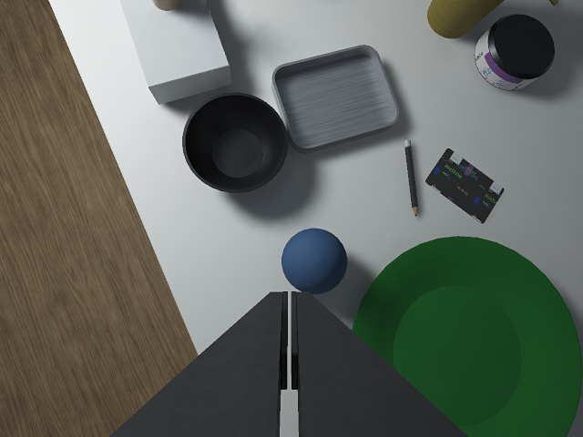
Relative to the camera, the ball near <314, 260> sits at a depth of 0.317 m.
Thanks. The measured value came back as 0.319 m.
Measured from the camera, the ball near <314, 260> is 0.319 m away.
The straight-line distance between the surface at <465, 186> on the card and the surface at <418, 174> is 0.059 m.
